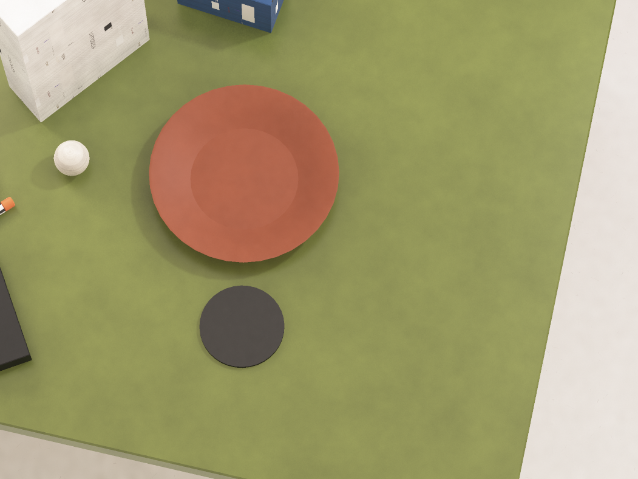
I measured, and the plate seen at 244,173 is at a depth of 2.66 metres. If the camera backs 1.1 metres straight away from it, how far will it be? 3.76 metres
